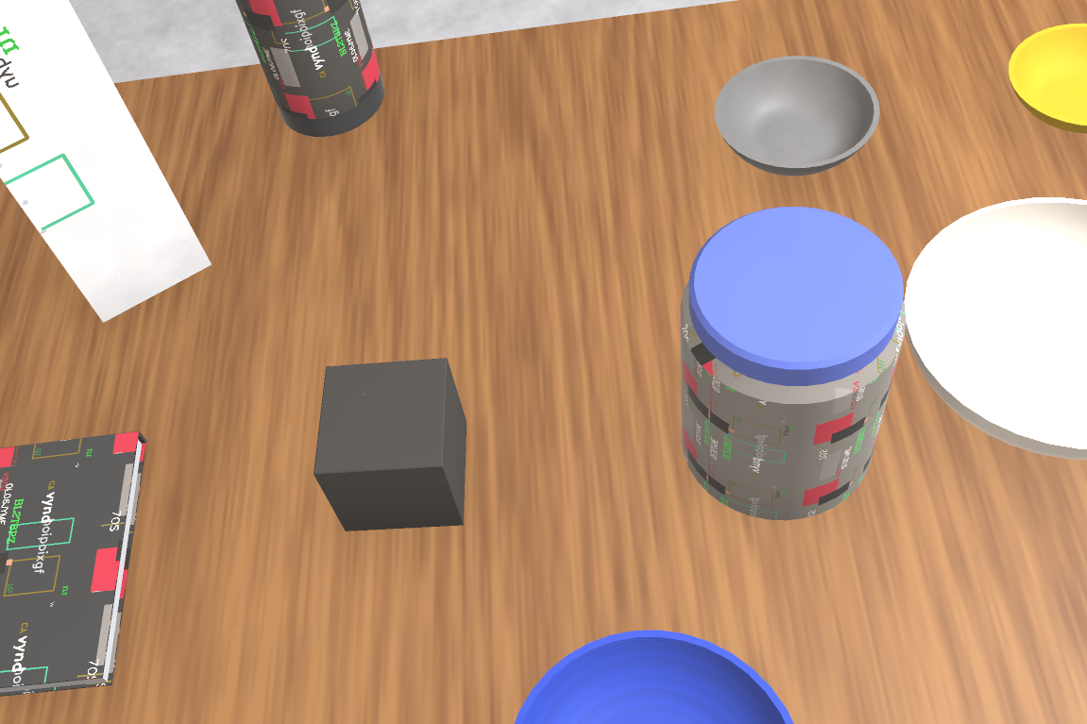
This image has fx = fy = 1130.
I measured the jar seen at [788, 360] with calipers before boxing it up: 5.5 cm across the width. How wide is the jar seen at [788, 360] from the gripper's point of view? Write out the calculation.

Real size ≈ 5.5 cm (your figure)
No estimate is needed, so the answer is 5.5 cm.
